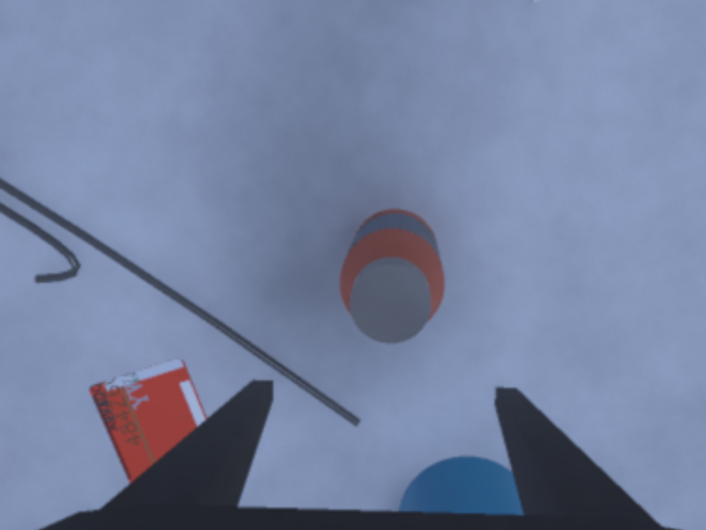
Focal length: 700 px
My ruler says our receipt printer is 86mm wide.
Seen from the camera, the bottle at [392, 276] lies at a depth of 253mm.
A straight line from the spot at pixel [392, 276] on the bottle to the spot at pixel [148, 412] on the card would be 191mm long.
